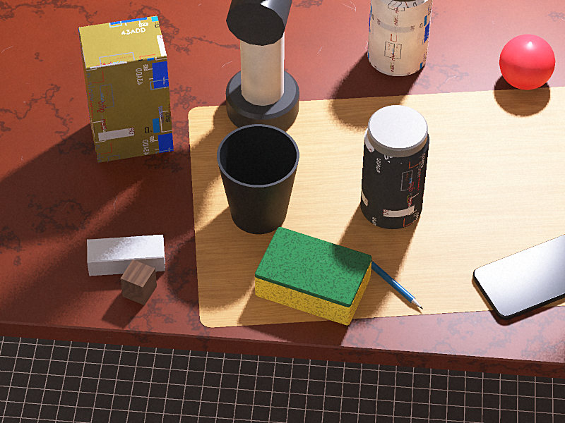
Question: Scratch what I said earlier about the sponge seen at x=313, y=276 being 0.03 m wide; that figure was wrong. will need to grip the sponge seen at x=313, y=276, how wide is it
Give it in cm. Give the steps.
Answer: Distance ≈ 188.1 cm
Opposite edges: (301, 310), (324, 240)
Size in the image = √((324 − 301)² + (310 − 240)²) = 74 px
Focal length ≈ 1720 px
Actual size = distance × size in the image ÷ focal length = 188.1 × 74 ÷ 1720 = 8.1 cm
